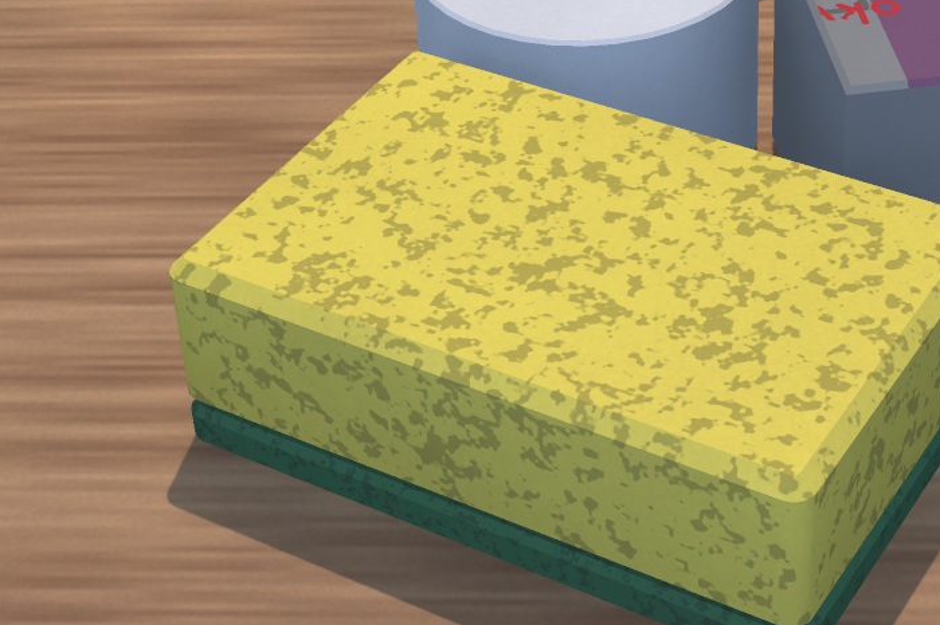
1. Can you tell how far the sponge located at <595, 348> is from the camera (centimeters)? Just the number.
27.8
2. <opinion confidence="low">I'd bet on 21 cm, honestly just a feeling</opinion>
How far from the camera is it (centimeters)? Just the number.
27.8
